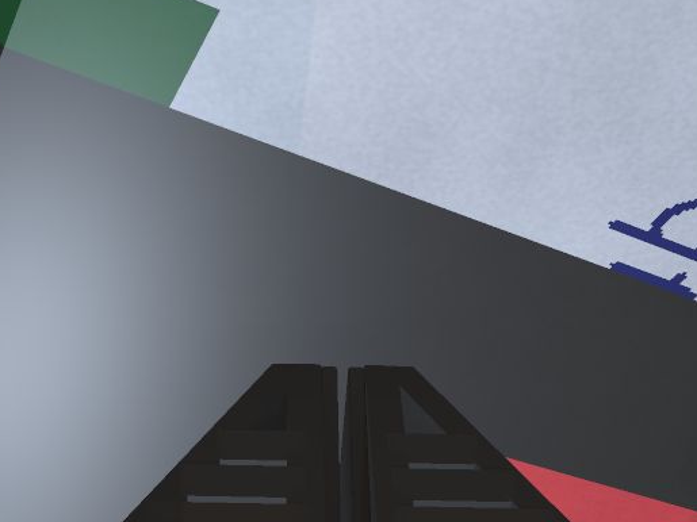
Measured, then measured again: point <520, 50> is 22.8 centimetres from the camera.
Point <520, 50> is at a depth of 22.8 centimetres.
